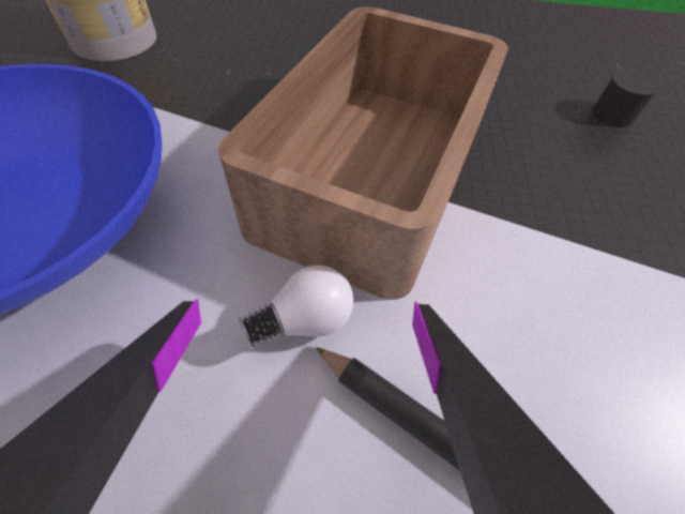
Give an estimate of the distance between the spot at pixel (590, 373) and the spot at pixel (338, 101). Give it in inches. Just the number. 7.6
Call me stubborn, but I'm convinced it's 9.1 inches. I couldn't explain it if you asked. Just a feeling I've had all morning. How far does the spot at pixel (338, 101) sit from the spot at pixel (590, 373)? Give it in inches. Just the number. 7.6
